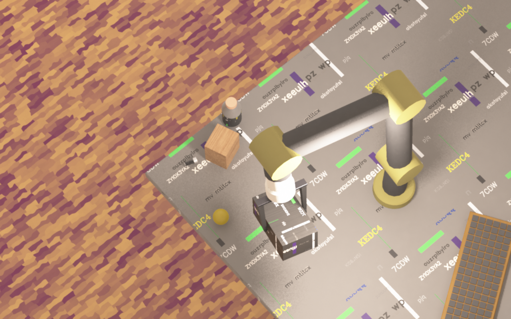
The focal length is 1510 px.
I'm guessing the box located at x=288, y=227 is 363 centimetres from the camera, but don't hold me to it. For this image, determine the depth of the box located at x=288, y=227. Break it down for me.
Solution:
True span ≈ 11.0 cm
Edges: (269, 239), (307, 215)
Span in the image = √((307 - 269)² + (239 - 215)²) = 45 px
Depth = focal length × true span / span in the image = 1510 × 11.0 / 45 = 369.1 cm
